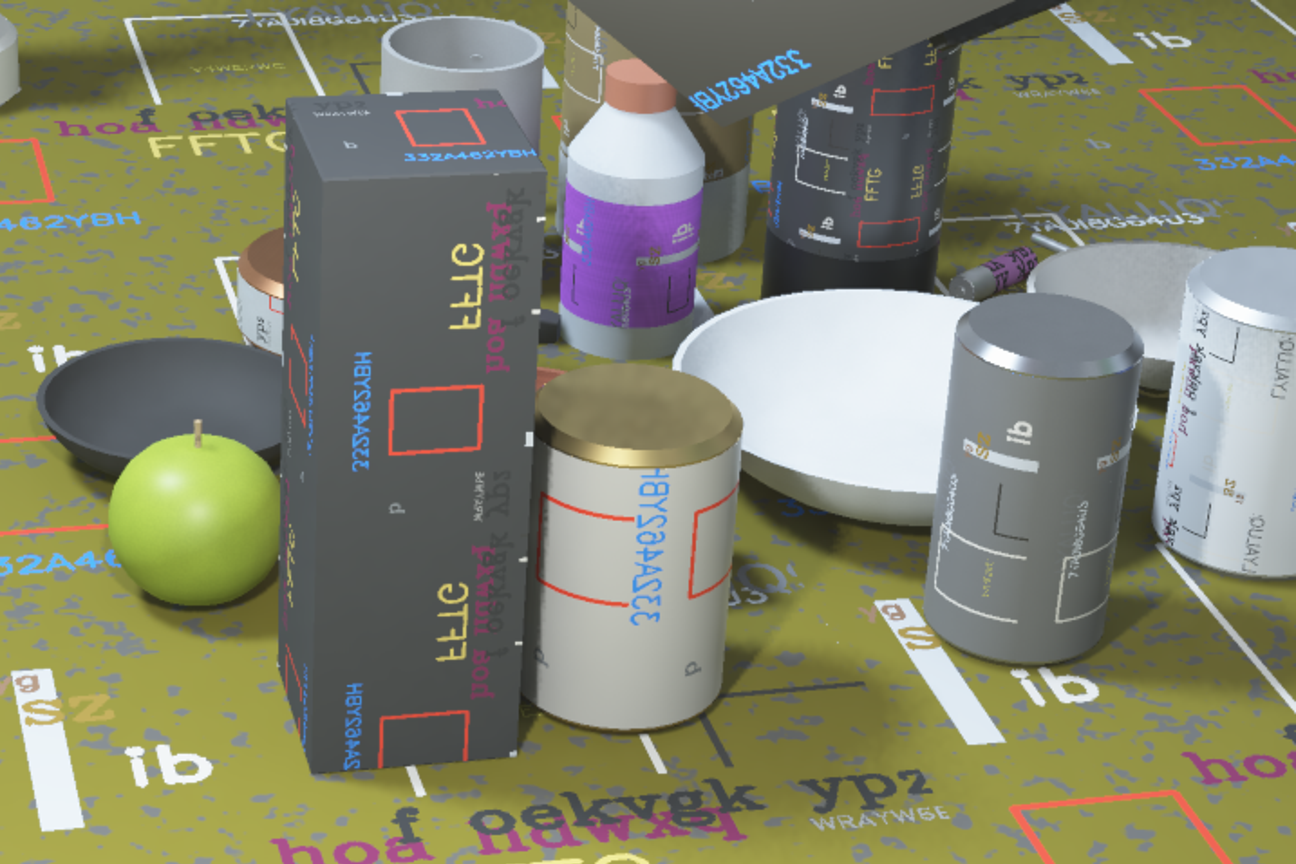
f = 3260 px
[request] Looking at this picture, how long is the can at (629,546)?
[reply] around 5 inches
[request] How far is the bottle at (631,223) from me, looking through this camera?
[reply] around 53.6 inches
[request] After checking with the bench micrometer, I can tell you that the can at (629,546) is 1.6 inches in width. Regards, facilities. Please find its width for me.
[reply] 1.6 inches
